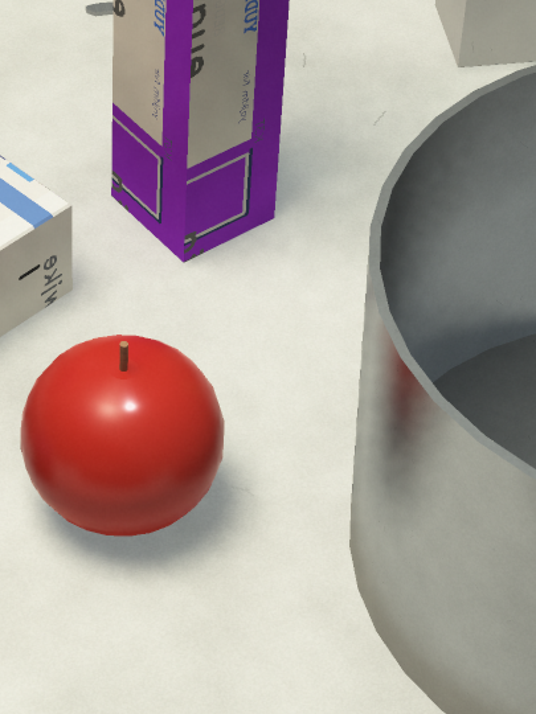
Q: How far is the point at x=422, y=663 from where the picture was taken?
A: 0.753 m.
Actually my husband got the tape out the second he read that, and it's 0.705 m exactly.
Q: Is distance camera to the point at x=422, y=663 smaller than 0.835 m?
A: Yes.
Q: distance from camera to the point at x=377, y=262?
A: 0.674 m.
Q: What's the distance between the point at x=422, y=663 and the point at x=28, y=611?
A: 0.11 m.
